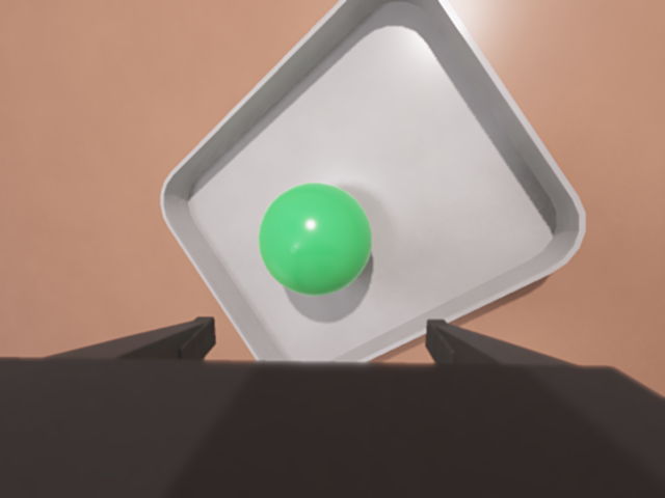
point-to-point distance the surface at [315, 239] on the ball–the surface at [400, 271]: 3 inches.
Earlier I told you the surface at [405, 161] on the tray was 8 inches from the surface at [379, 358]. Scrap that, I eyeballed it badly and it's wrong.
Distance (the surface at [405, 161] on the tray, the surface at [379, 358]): 6 inches.
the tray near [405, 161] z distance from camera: 7 inches.
